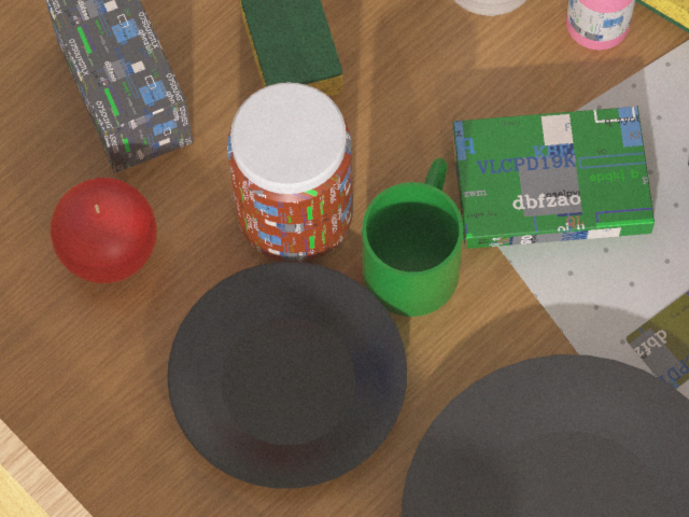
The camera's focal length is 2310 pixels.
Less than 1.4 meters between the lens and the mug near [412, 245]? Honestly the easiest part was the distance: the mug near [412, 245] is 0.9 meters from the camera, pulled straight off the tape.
yes
